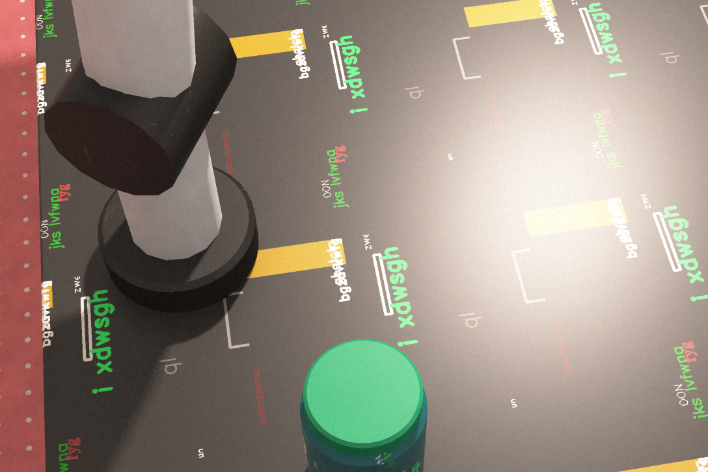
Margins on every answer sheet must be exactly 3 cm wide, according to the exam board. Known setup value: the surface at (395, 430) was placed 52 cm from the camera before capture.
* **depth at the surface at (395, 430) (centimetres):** 52
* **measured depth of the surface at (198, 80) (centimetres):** 55.4
